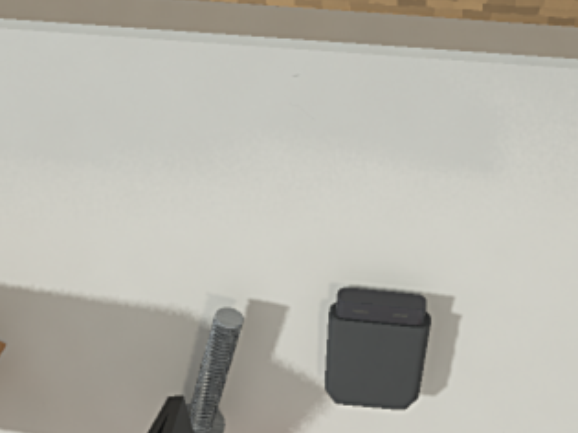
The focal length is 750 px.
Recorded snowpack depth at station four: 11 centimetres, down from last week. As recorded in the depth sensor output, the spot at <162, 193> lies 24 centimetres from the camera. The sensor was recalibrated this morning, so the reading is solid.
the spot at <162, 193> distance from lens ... 24 centimetres
